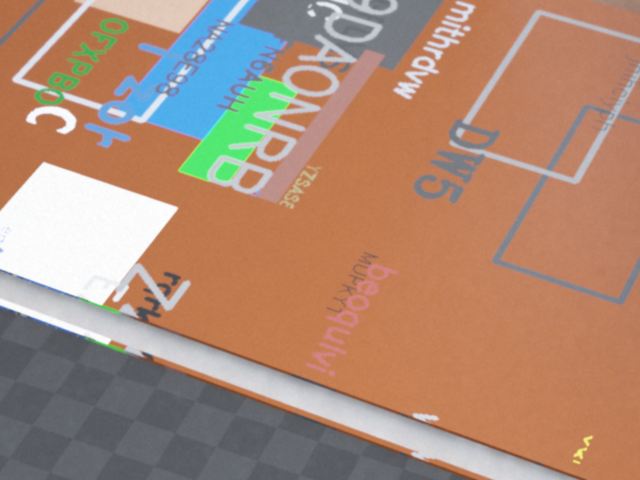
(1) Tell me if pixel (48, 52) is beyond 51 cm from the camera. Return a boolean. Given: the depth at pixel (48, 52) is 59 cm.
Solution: True
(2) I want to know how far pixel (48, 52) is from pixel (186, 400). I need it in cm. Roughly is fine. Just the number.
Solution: 14
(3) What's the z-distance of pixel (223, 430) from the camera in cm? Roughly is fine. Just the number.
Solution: 50
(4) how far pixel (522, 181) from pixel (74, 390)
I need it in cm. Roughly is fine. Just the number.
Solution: 15
